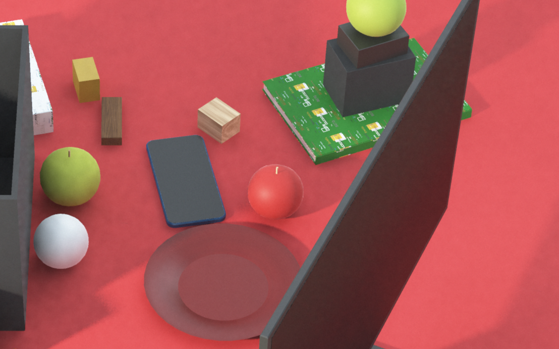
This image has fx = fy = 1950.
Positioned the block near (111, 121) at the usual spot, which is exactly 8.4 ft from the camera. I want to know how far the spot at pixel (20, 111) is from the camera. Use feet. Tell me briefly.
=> The distance between the lens and the spot at pixel (20, 111) is 7.4 ft.
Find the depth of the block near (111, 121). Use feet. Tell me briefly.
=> The camera is separated from the block near (111, 121) by 8.4 ft.
